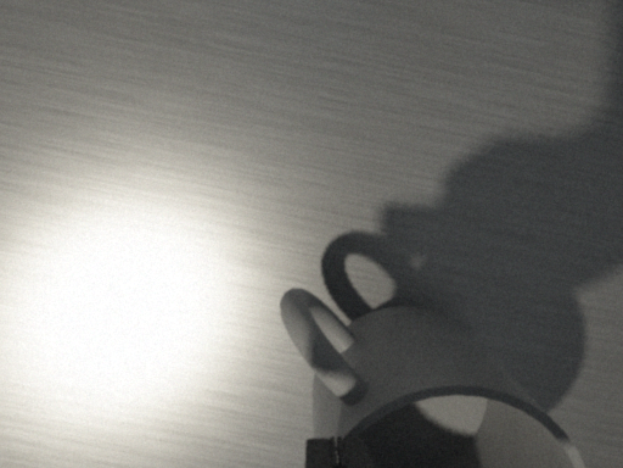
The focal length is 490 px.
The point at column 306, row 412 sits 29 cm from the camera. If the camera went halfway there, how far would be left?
14.5 cm
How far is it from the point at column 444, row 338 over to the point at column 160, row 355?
16.1 cm
